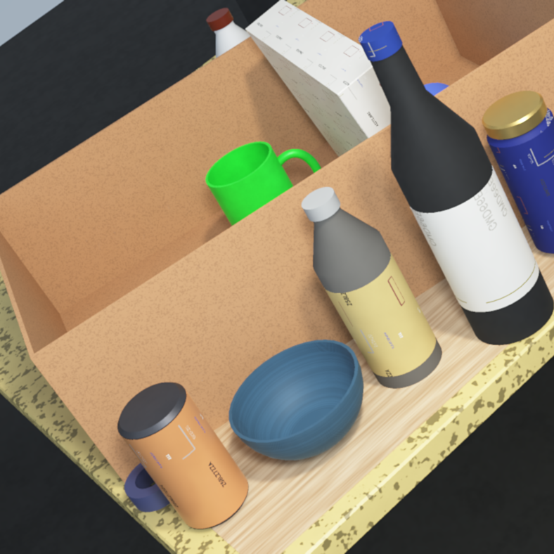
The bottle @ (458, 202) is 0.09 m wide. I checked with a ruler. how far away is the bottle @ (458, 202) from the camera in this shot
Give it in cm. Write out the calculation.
Real size = 9.0 cm (given)
Edges: (407, 202), (489, 161)
Size in the image = sqrt((489 - 407)^2 + (202 - 161)^2) = 92 px
Focal length ≈ 1270 px
Depth = focal length * real size / size in the image = 1270 * 9.0 / 92 = 124.2 cm
